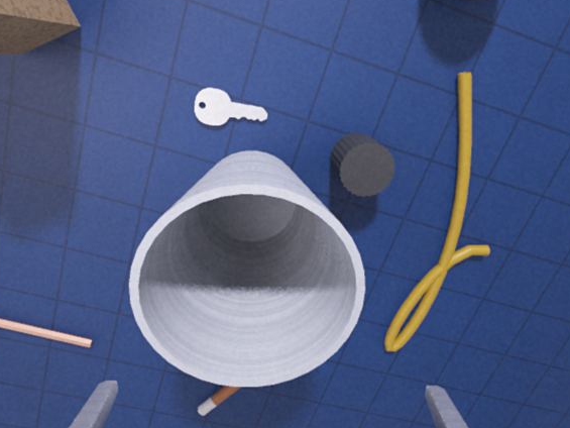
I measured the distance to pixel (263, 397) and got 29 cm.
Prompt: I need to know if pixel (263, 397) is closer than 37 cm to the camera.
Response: Yep.

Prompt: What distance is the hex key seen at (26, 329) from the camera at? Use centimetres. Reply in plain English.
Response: The z-distance from the camera to the hex key seen at (26, 329) is 25 cm.

